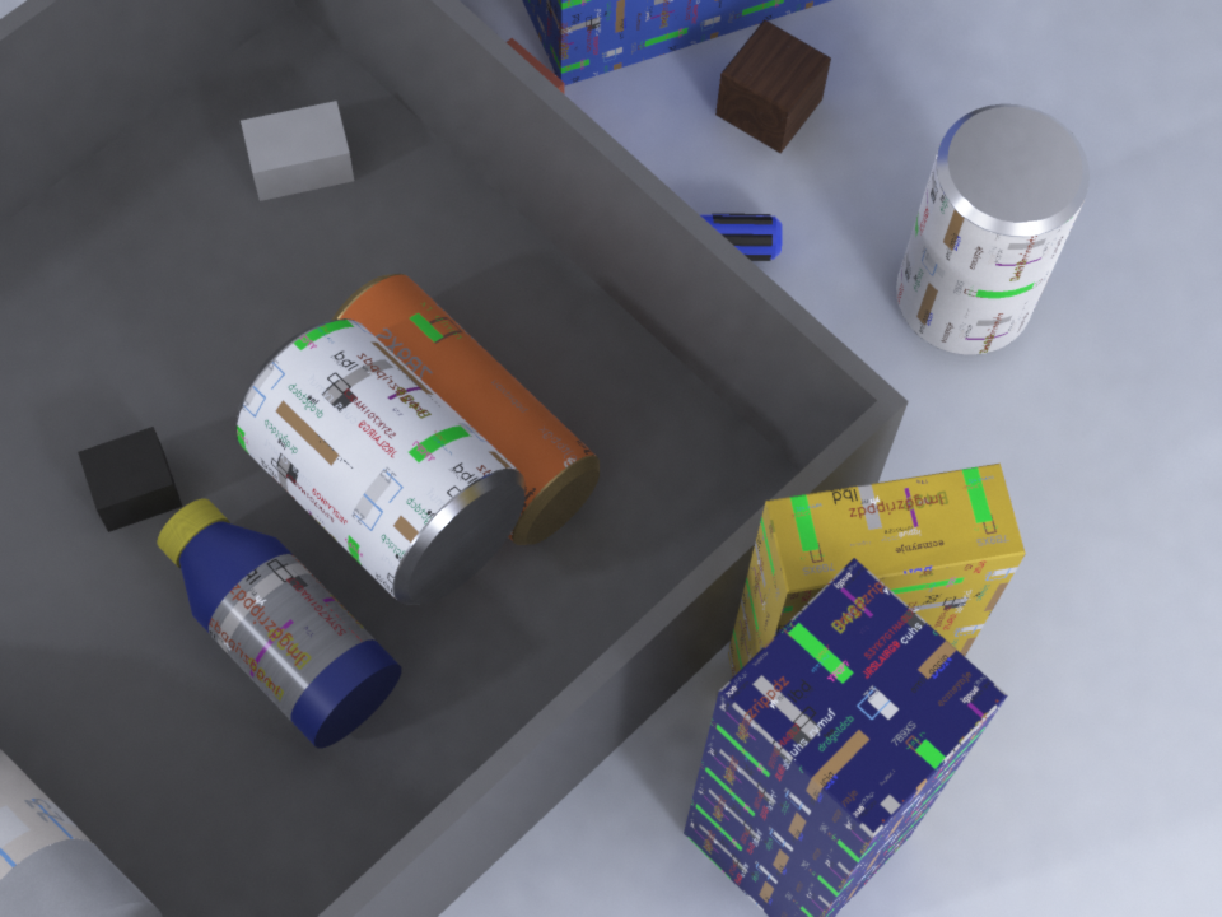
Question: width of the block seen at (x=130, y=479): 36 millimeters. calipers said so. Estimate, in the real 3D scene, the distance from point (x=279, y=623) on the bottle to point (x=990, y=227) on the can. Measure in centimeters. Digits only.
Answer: 34.4

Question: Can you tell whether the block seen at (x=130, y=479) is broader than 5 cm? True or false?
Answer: False

